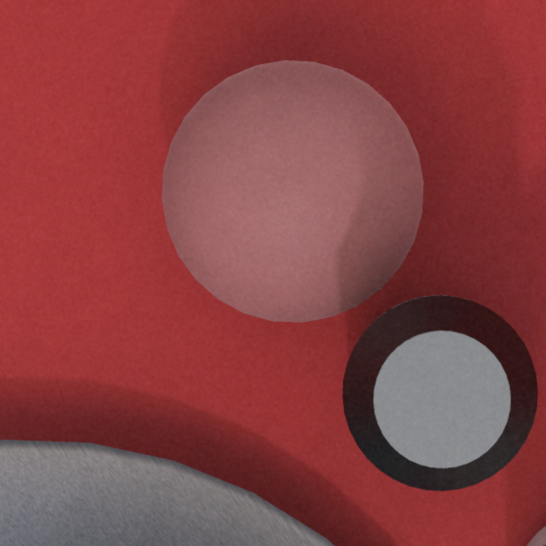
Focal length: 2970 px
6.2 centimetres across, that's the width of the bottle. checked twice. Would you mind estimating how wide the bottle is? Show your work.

Real size = 6.2 cm (given)
Answer: 6.2 cm
